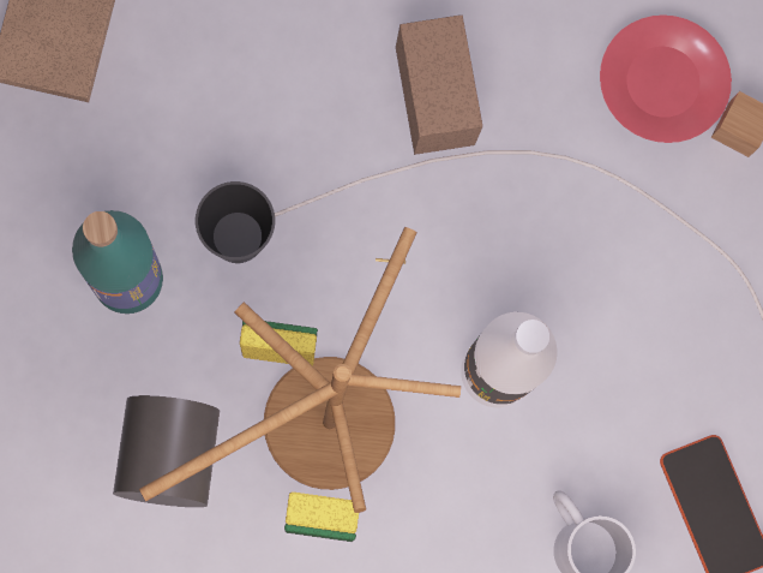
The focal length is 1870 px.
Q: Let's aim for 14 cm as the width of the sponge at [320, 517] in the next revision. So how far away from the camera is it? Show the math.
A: Actual size ≈ 3.6 cm
Edges: (319, 537), (325, 497)
Size in pixels = √((325 - 319)² + (537 - 497)²) = 40 px
Distance from the camera = focal length · actual size / size in pixels = 1870 · 3.6 / 40 = 168.3 cm
